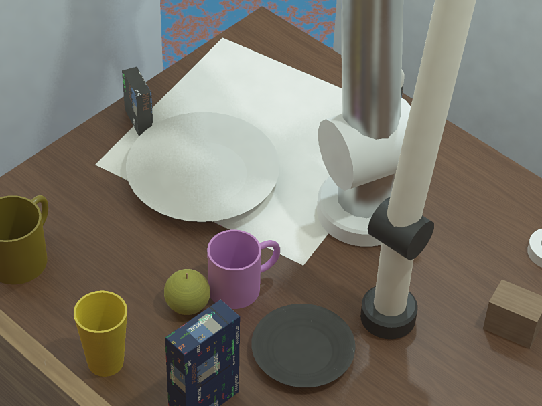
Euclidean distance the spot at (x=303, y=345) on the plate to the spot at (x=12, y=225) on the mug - 0.47 m
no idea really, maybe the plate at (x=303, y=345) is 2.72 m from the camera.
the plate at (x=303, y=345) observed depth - 1.9 m
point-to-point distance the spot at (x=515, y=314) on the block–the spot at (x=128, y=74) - 0.72 m
